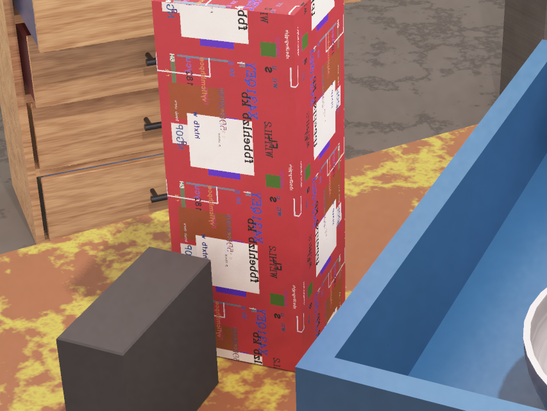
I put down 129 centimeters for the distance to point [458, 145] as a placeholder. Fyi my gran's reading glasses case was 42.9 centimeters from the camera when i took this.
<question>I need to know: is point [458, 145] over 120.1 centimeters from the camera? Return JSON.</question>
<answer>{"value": false}</answer>
